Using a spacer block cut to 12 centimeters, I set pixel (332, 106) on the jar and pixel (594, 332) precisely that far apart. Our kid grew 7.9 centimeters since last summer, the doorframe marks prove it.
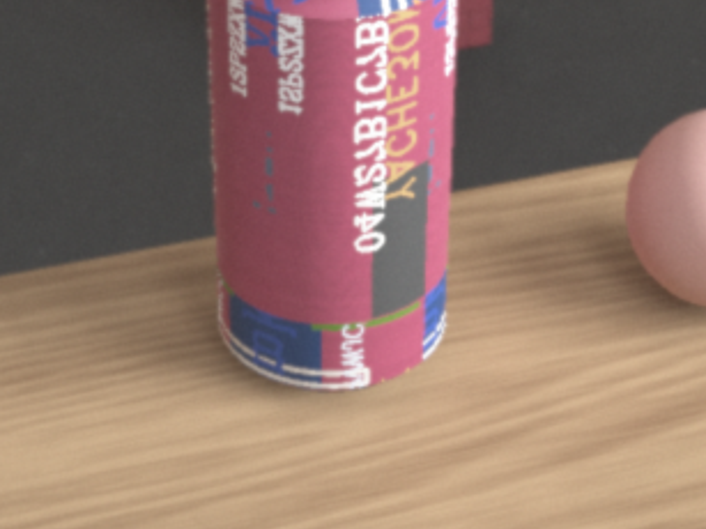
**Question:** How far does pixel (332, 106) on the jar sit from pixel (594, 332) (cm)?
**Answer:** 12 centimeters.

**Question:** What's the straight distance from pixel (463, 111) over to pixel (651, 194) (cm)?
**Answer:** Roughly 166.3 centimeters.

